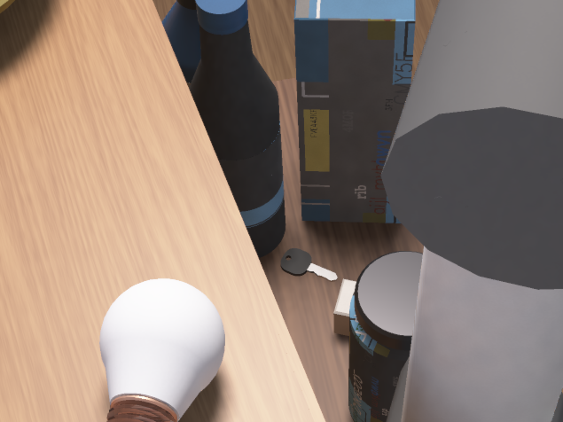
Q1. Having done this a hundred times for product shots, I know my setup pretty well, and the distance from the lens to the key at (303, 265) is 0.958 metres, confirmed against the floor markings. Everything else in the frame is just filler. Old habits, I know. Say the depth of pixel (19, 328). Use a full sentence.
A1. The z-distance from the camera to pixel (19, 328) is 0.549 metres.

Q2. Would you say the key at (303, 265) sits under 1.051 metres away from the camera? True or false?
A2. true

